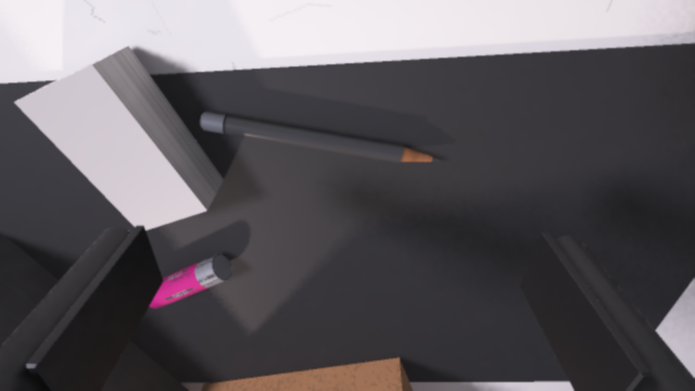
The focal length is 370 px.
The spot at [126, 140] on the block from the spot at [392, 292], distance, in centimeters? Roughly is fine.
15 cm
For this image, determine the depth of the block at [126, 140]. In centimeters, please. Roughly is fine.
13 cm
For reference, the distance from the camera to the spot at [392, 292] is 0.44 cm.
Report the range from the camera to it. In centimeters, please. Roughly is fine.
That 0.44 cm doesn't fit this picture. I'd estimate 21 cm.
